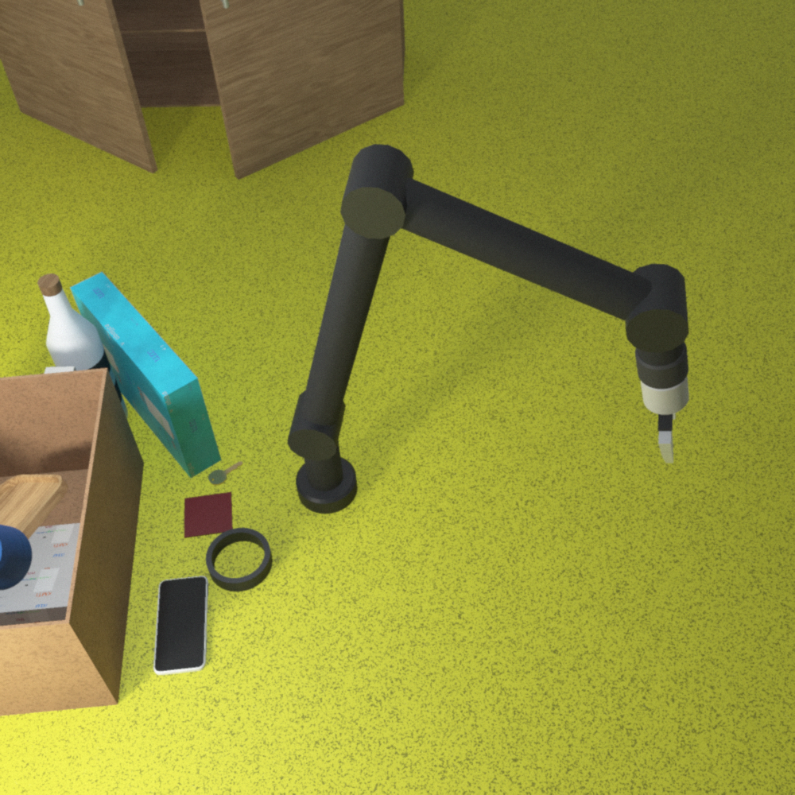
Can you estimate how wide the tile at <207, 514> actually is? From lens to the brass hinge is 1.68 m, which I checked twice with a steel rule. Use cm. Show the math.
Depth ≈ 149.6 cm
Edge pixels: (184, 518), (231, 511)
Apparent span = √((231 - 184)² + (518 - 511)²) = 48 px
Focal length ≈ 1000 px
Actual span = depth × apparent span / focal length = 149.6 × 48 / 1000 = 7.2 cm
